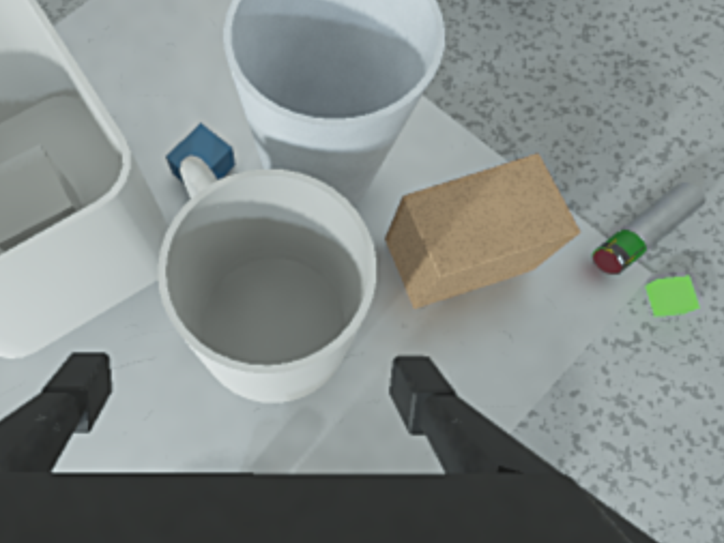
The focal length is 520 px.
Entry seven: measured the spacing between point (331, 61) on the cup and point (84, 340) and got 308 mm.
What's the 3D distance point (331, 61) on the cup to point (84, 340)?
308 mm.
